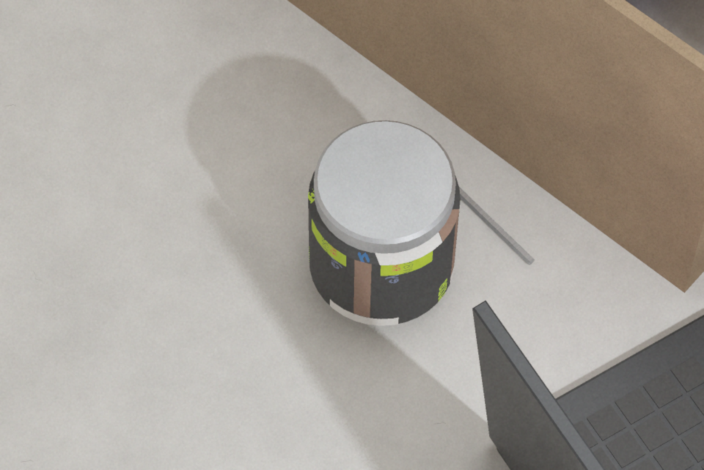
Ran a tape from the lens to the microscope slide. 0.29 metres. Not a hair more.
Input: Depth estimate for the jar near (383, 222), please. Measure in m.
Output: 1.37 metres
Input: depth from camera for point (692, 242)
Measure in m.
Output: 1.41 metres
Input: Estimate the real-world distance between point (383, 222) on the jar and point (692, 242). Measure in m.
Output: 0.18 metres
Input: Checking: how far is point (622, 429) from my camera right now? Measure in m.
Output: 1.41 metres
